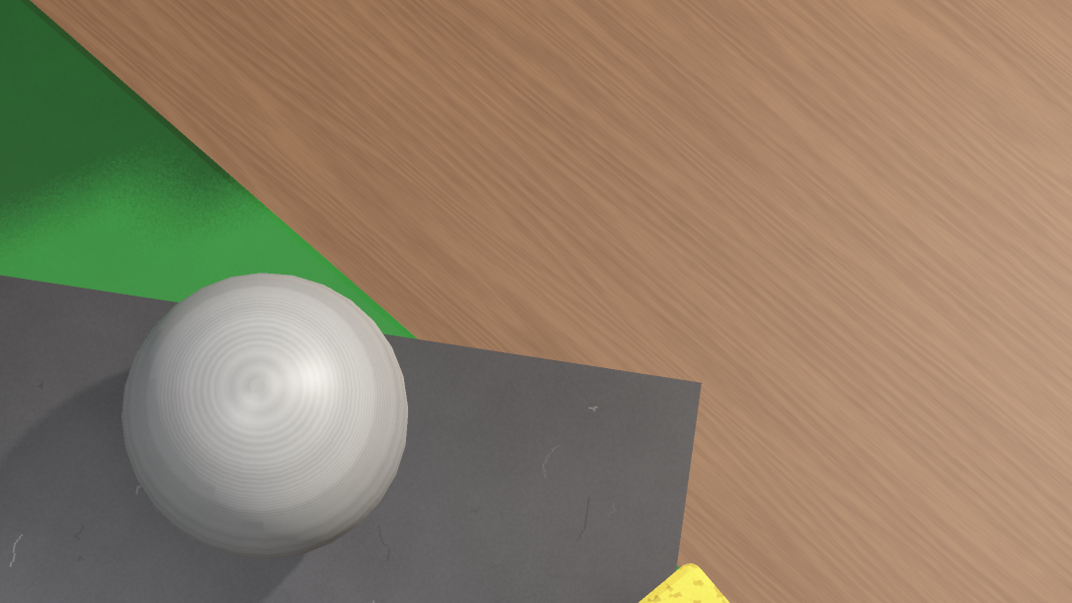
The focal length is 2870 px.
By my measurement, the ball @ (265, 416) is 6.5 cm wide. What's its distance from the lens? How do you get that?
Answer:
True size ≈ 6.5 cm (given)
Opposite edges: (164, 516), (366, 314)
Apparent size = √((366 − 164)² + (516 − 314)²) = 286 px
Distance from the camera = focal length × true size ÷ apparent size = 2870 × 6.5 ÷ 286 = 65.2 cm
